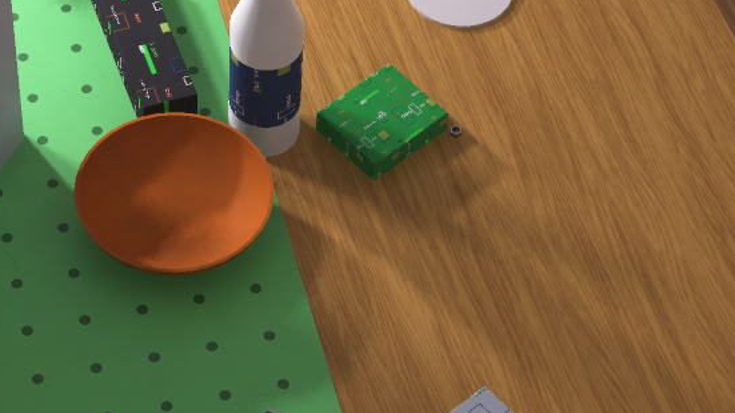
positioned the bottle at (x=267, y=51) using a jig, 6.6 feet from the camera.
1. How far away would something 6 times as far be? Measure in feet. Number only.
39.6
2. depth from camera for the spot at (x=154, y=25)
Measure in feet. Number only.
7.1
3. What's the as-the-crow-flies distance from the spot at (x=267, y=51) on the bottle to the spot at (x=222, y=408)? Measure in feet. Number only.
0.9
